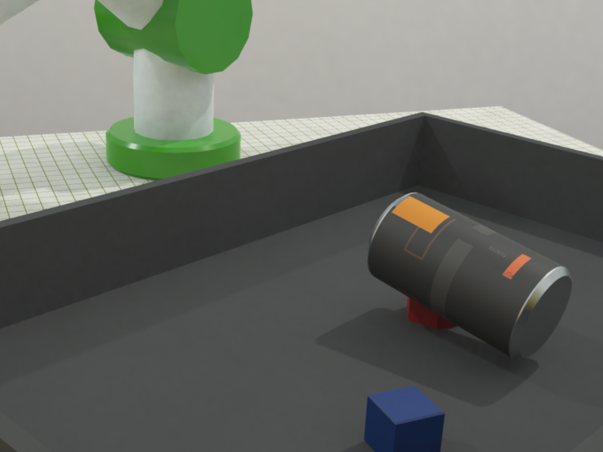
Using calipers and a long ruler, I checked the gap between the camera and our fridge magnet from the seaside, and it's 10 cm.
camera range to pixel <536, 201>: 87 cm
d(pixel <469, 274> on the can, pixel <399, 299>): 11.8 cm
